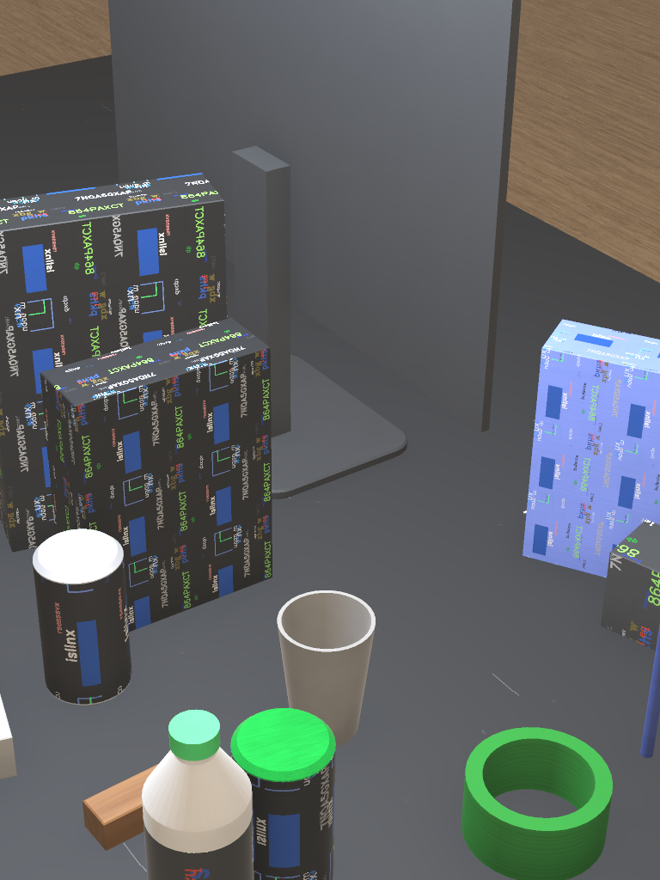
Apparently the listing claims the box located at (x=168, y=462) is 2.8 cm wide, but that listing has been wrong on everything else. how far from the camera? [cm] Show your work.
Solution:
Real span ≈ 17.6 cm
Edge pixels: (51, 487), (271, 465)
Span in pixels = √((271 − 51)² + (487 − 465)²) = 221 px
Focal length ≈ 1600 px
Depth = focal length × real span ÷ span in pixels = 1600 × 17.6 ÷ 221 = 127.4 cm
